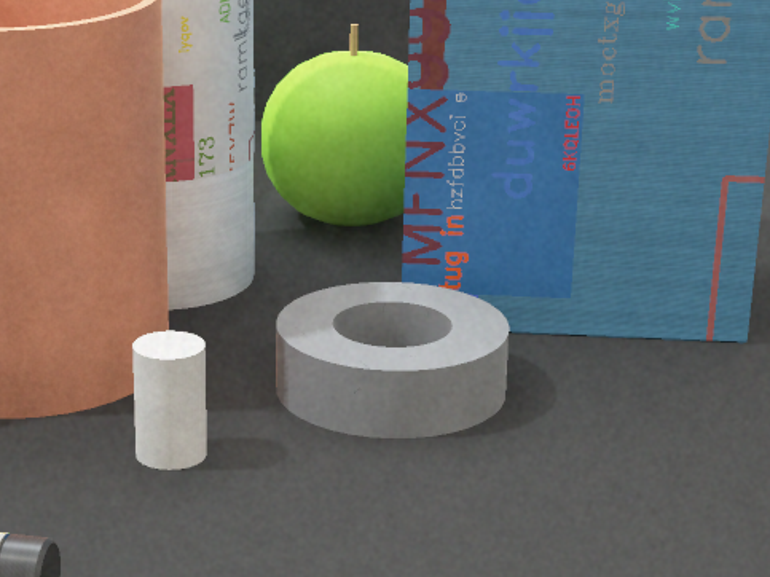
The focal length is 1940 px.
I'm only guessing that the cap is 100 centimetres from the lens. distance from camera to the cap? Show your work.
True size ~ 1.7 cm
Edges: (135, 401), (205, 400)
Size in pixels = sqrt((205 - 135)**2 + (401 - 400)**2) = 70 px
Depth = focal length * true size / size in pixels = 1940 * 1.7 / 70 = 47.1 cm
